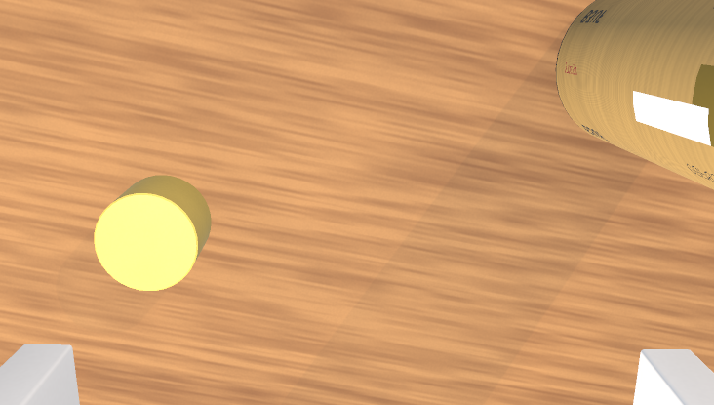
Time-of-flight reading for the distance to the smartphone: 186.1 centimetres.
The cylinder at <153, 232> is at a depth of 22.3 centimetres.
